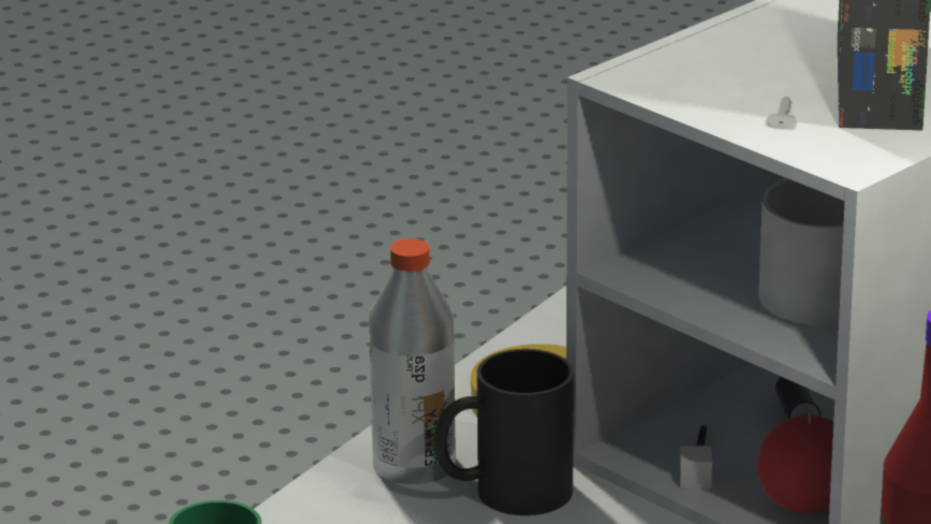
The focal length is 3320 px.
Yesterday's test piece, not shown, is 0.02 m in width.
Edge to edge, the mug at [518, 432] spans 0.1 m.
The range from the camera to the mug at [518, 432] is 2.51 m.
